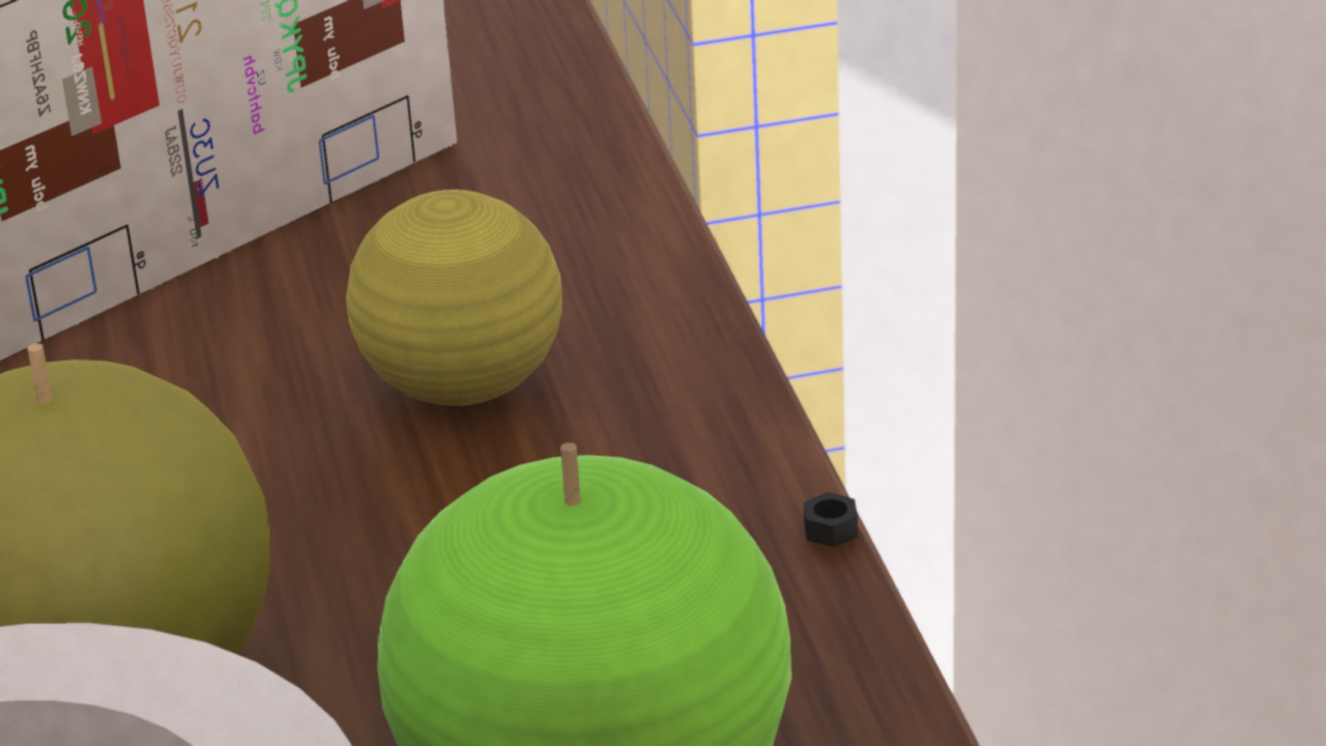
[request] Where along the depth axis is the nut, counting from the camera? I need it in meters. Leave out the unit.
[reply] 0.556
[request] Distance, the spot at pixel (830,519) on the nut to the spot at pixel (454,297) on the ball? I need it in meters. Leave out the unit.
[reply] 0.085
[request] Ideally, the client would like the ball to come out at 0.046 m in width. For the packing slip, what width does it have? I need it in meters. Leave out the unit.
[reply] 0.042
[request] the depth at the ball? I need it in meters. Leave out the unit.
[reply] 0.577
